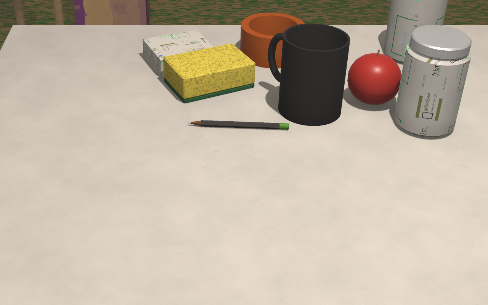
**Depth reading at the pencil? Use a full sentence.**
Relative to the camera, the pencil sits at a depth of 89.1cm.

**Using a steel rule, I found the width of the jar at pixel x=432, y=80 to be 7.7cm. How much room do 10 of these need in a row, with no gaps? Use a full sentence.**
Going by the figure you gave, it's 77cm.

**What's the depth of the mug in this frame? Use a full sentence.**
The mug is at a depth of 86.7cm.

